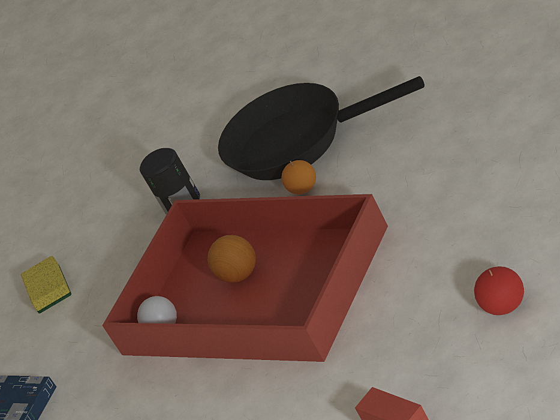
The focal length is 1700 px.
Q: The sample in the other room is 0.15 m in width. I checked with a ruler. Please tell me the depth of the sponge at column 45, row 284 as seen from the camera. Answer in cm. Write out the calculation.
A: Real size ≈ 7.3 cm
Opposite edges: (28, 294), (63, 274)
Size in pixels = √((63 - 28)² + (294 - 274)²) = 40 px
Distance from the camera = focal length × real size / size in pixels = 1700 × 7.3 / 40 = 310.2 cm
